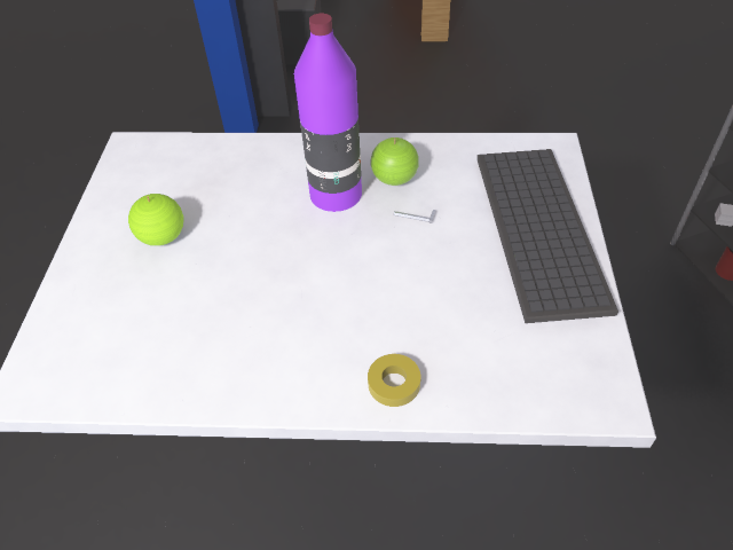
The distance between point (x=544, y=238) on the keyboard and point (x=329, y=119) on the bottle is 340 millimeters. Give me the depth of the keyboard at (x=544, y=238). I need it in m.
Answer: 0.935 meters
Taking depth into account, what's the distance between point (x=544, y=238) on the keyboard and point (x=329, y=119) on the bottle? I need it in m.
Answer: 0.34 meters
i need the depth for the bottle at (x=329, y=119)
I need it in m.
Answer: 0.88 meters
